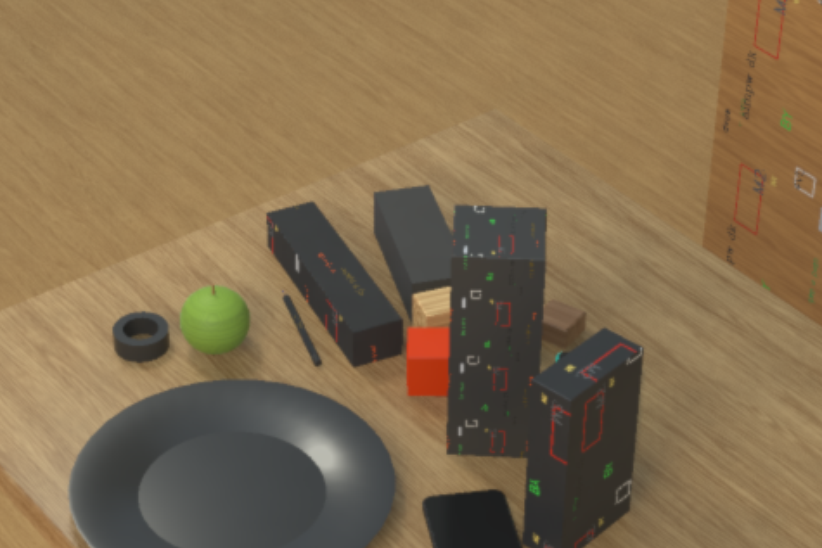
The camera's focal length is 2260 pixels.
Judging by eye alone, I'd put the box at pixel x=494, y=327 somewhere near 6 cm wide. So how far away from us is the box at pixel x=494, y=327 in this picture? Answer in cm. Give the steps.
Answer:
True size ≈ 7.2 cm
Edges: (450, 329), (539, 333)
Size in pixels = √((539 − 450)² + (333 − 329)²) = 89 px
Depth = focal length × true size ÷ size in pixels = 2260 × 7.2 ÷ 89 = 182.8 cm
